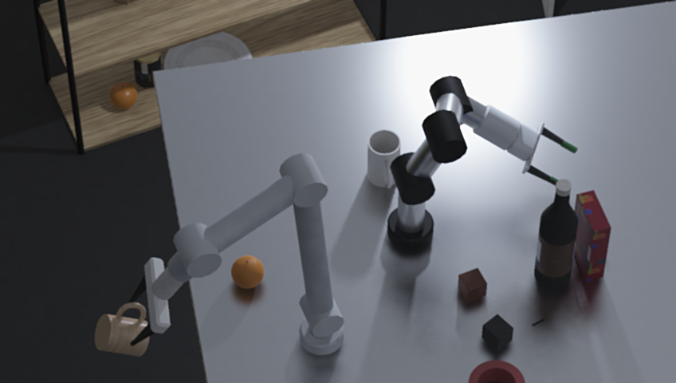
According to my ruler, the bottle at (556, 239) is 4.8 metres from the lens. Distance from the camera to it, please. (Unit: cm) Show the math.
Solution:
Distance from the camera = 480.0 cm (your figure)
So the depth is 480.0 cm.
